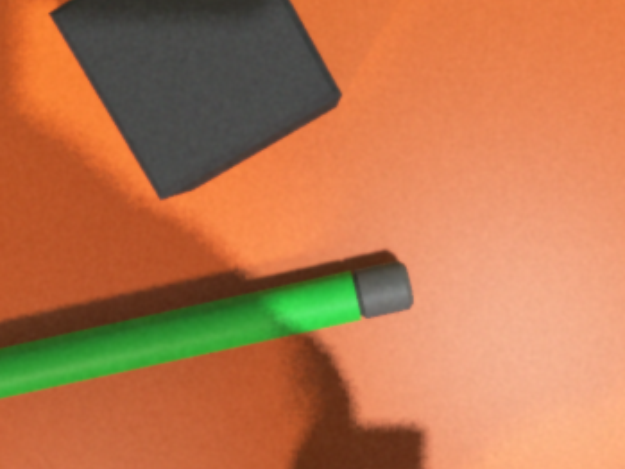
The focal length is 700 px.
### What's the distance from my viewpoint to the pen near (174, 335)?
126 mm

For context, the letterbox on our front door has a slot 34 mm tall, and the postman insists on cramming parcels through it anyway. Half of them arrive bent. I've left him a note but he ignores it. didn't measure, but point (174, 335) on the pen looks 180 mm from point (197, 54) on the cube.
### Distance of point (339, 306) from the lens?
126 mm

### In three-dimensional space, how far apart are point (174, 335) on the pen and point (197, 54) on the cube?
52 mm

